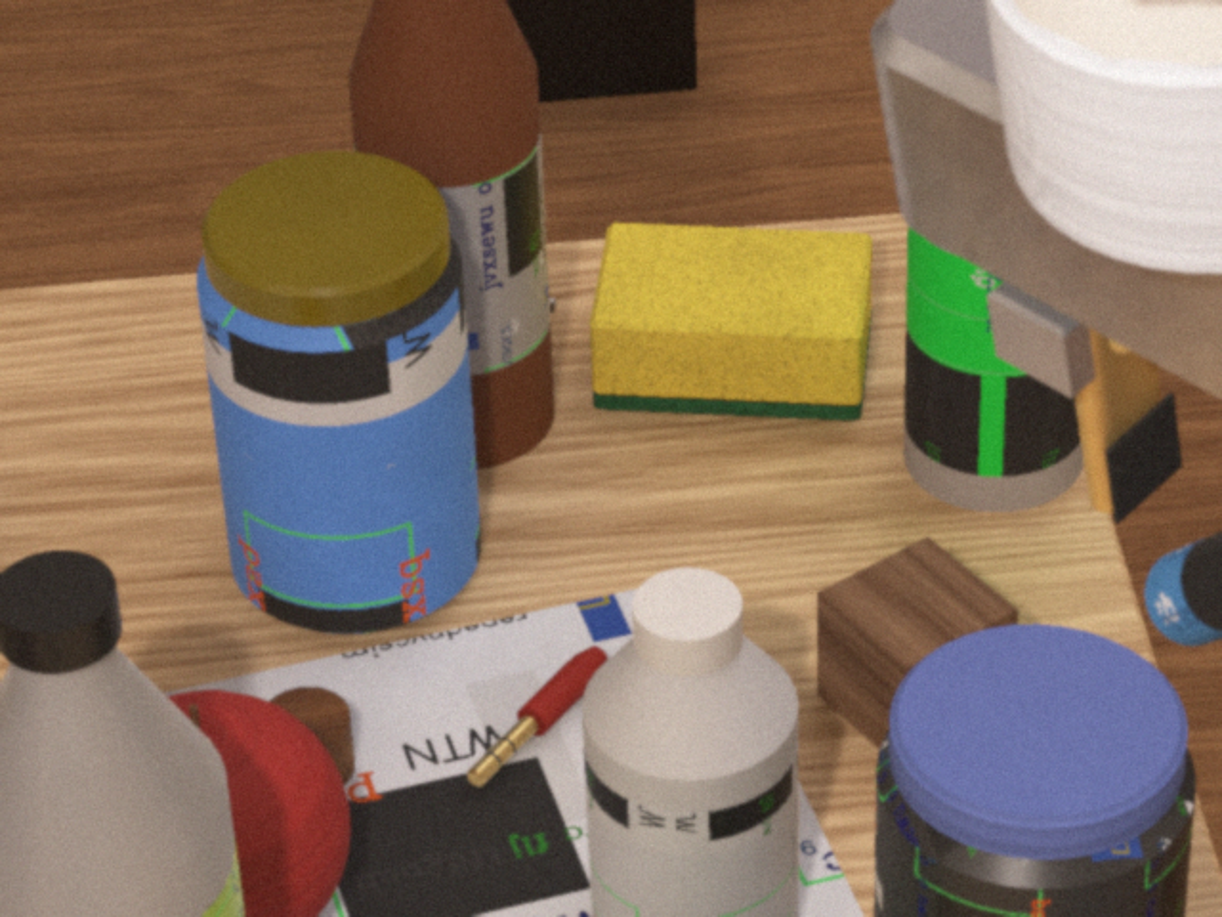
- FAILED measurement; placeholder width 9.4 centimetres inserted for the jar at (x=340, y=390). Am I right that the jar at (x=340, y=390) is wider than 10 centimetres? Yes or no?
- No
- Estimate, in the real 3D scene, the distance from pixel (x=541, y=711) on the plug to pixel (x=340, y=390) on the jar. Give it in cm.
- Roughly 11.7 centimetres
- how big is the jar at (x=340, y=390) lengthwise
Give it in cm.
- Roughly 15.2 centimetres
